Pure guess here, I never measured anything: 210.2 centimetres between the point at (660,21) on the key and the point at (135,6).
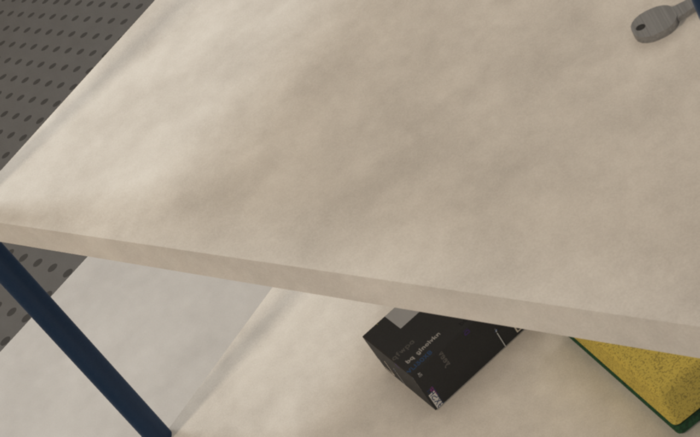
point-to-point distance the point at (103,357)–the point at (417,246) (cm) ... 33.1
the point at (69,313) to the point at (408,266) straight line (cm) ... 56.4
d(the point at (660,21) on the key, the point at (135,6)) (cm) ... 272.3
